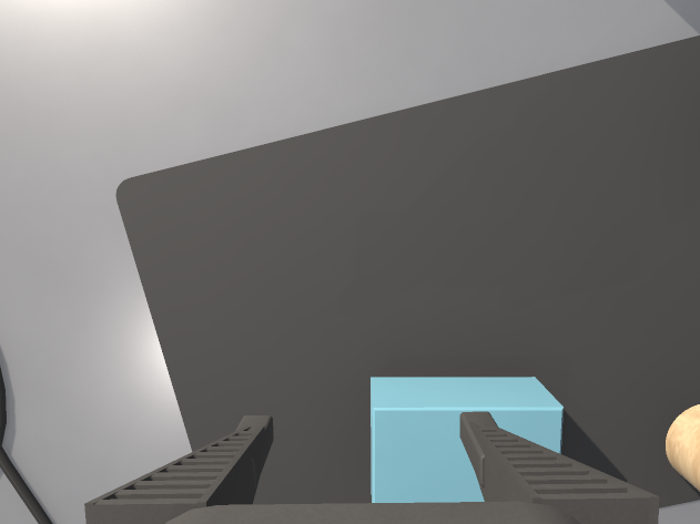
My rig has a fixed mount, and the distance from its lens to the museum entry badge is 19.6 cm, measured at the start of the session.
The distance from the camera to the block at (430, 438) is 21.2 cm.
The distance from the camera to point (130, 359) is 24.8 cm.
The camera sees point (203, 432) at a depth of 25.2 cm.
